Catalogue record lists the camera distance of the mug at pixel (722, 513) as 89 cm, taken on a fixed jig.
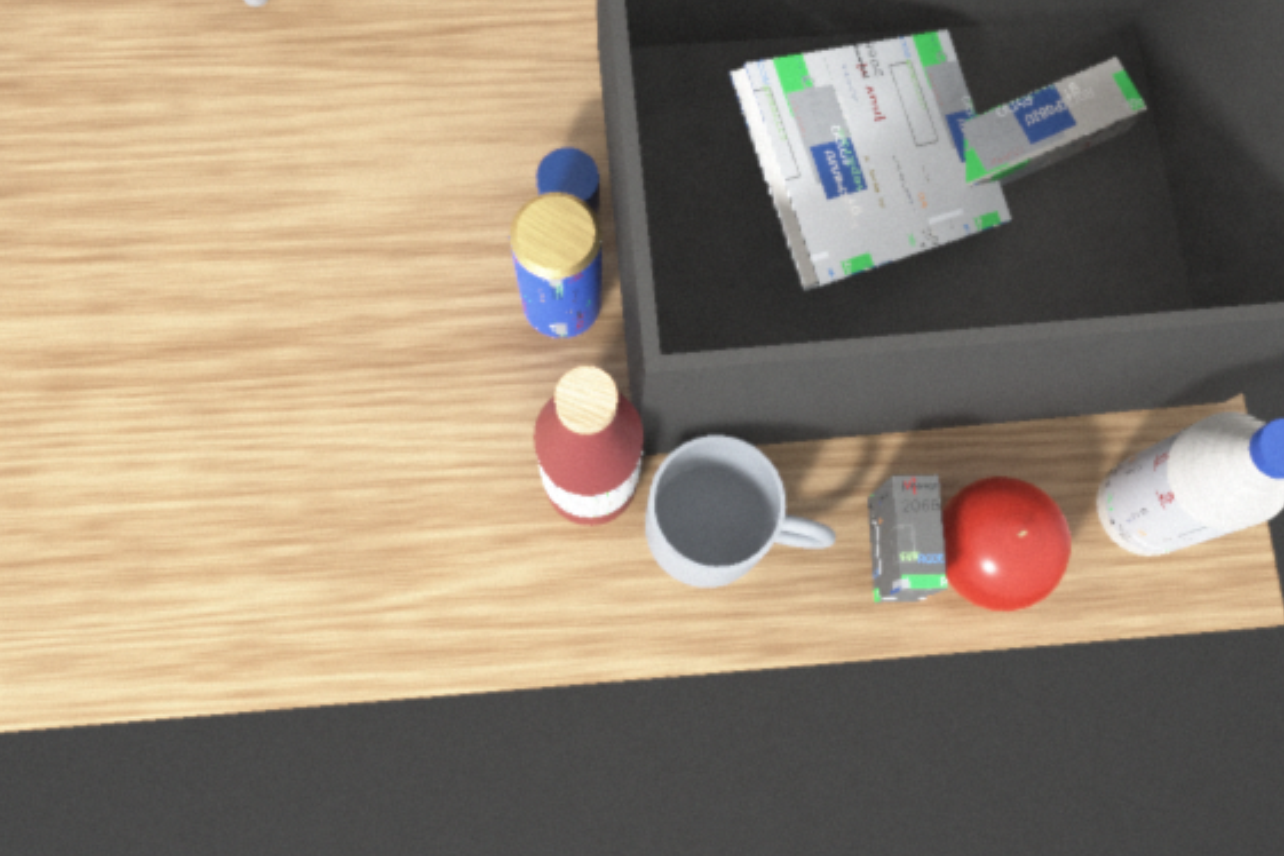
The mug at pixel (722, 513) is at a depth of 89 cm.
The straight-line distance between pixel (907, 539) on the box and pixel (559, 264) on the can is 26 cm.
